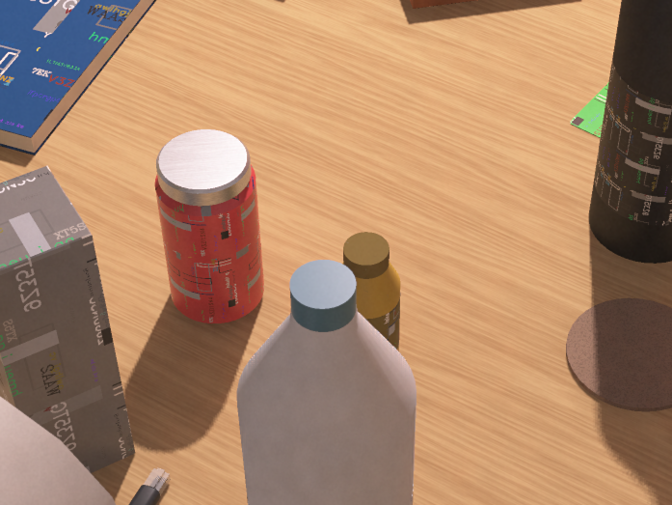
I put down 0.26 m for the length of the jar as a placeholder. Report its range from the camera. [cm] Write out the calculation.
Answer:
Actual size ≈ 14.0 cm
Edge pixels: (197, 131), (226, 322)
Size in the image = √((226 − 197)² + (322 − 131)²) = 193 px
Focal length ≈ 1490 px
Depth = focal length × actual size ÷ size in the image = 1490 × 14.0 ÷ 193 = 108.1 cm
